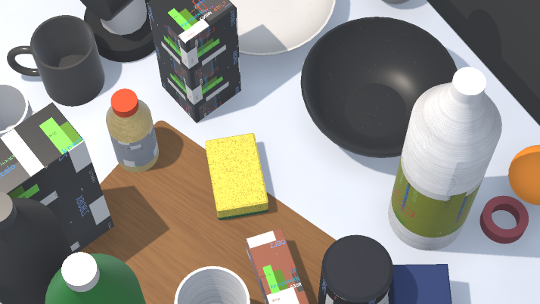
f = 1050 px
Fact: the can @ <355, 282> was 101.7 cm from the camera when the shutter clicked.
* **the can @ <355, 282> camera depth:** 101.7 cm.
